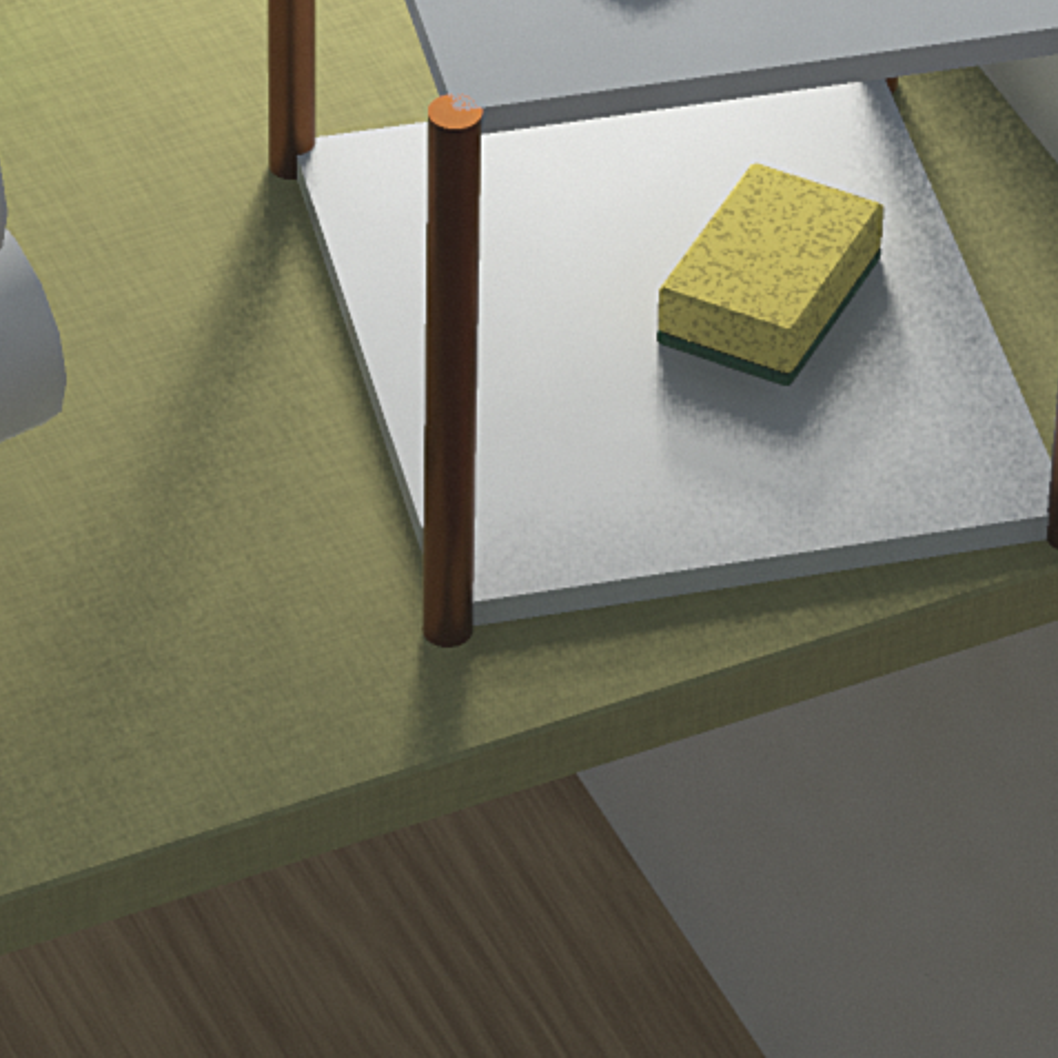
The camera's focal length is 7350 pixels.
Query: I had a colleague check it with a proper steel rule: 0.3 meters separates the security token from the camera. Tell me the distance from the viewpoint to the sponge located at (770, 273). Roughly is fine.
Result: The depth is 2.8 meters.
